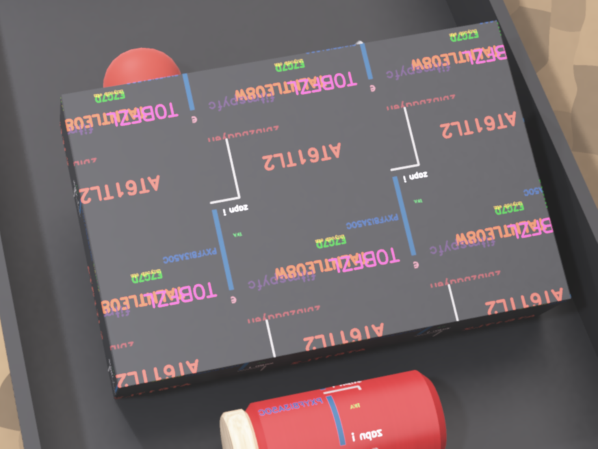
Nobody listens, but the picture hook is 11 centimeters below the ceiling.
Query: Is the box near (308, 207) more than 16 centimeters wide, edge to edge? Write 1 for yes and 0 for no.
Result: 1
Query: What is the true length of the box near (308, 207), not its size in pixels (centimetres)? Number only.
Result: 30.3
